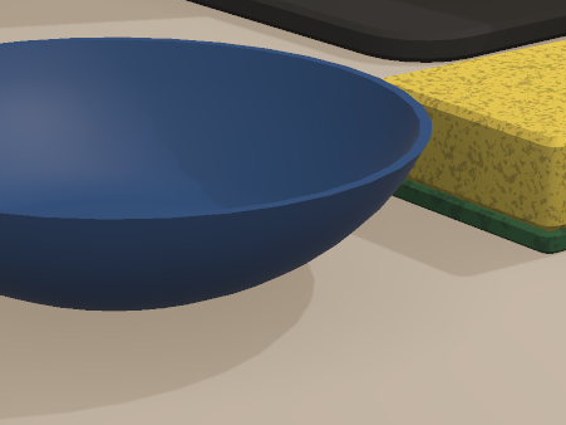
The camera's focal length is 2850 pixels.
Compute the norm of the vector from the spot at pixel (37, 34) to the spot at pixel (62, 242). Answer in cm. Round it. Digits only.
31
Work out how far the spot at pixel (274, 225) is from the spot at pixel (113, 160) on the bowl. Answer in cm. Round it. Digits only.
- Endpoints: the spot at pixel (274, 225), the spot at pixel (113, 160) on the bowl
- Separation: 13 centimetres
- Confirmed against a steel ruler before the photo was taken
13
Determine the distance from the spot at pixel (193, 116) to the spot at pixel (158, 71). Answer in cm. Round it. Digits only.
2
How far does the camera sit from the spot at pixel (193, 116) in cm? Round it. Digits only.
79
